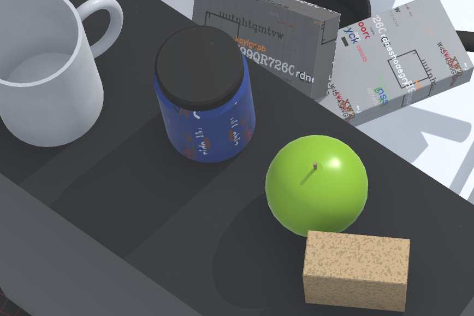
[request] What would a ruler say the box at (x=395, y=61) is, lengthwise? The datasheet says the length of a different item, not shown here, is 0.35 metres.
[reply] 0.15 metres
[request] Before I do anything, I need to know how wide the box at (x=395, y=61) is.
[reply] 0.1 metres
